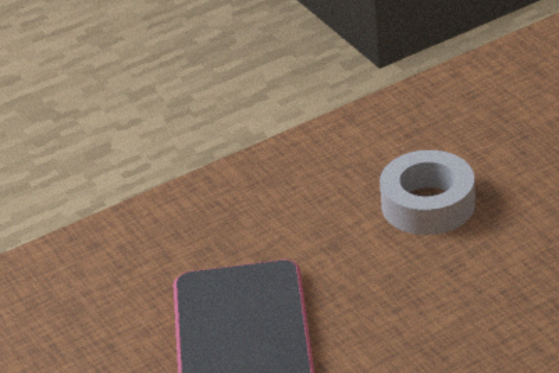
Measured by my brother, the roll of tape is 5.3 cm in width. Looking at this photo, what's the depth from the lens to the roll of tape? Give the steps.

True size ≈ 5.3 cm (from the question)
Edge pixels: (381, 192), (473, 192)
Size in pixels = 473 - 381 = 92 px
Focal length ≈ 1870 px
Depth = focal length * true size / size in pixels = 1870 * 5.3 / 92 = 107.7 cm
